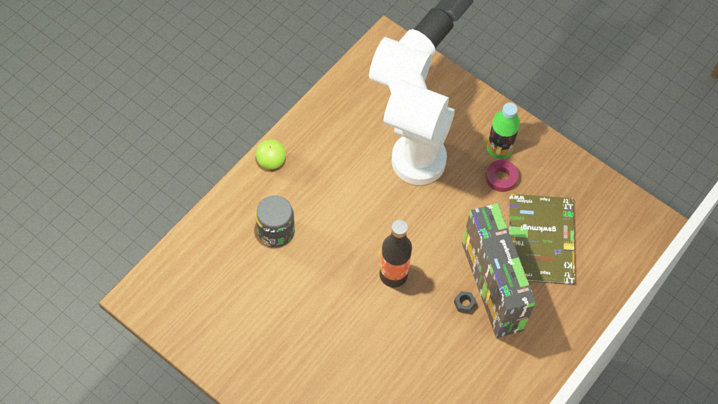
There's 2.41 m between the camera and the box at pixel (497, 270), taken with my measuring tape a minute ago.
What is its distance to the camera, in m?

2.41 m

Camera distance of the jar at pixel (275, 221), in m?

about 2.53 m

